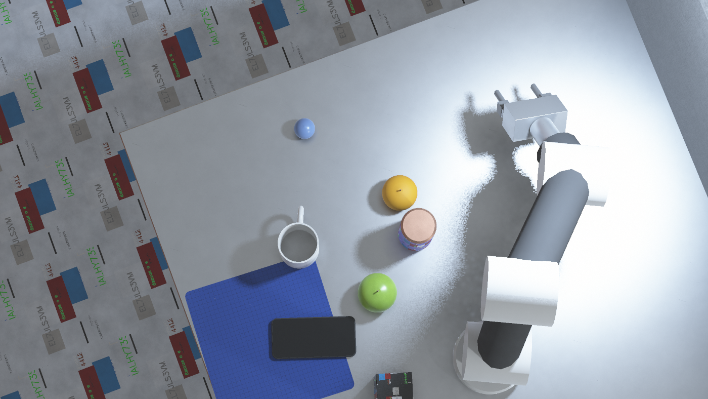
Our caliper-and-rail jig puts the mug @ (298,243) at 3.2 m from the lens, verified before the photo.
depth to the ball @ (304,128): 3.2 m
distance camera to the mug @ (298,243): 3.2 m
